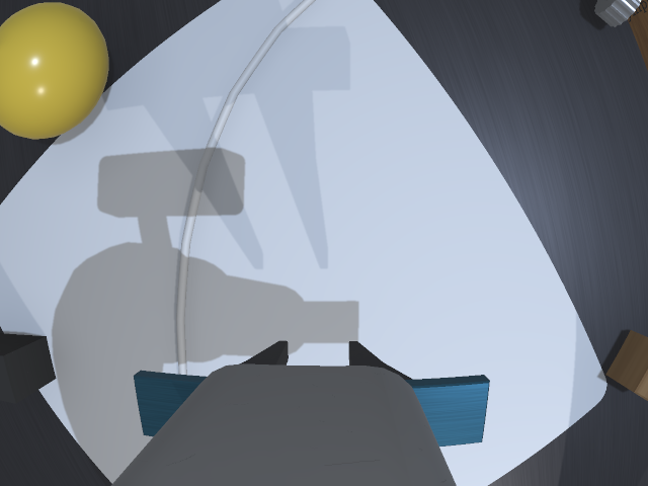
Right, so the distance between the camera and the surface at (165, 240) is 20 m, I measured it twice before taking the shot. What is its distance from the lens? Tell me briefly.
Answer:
20 m can't be right. It looks like about 20 cm.
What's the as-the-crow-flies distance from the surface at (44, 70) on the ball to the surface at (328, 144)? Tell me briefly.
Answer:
Estimated: 14.3 cm.
